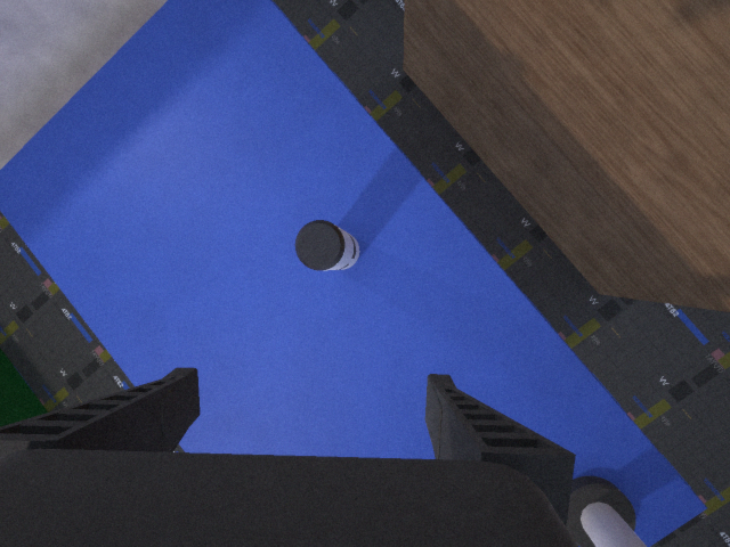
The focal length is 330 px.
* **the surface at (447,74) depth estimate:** 38 in.
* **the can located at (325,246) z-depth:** 14 in.
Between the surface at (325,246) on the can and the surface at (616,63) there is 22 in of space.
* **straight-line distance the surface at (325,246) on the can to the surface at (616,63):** 22 in.
